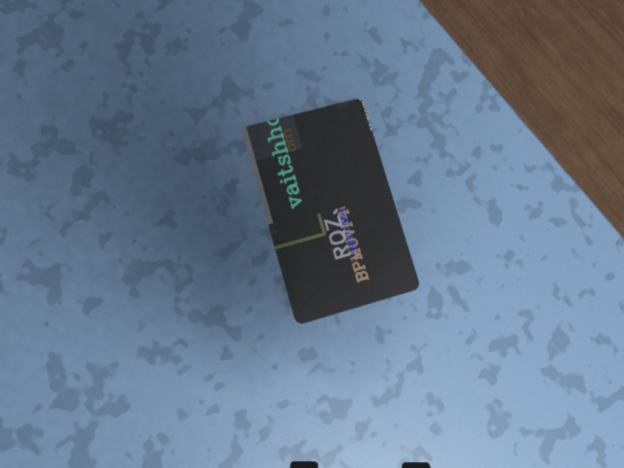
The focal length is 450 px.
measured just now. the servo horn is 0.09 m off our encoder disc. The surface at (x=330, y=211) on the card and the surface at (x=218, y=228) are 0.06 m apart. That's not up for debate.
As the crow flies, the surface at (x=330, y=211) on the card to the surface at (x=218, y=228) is 0.06 m.
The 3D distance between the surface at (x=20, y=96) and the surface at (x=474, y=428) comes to 0.297 m.
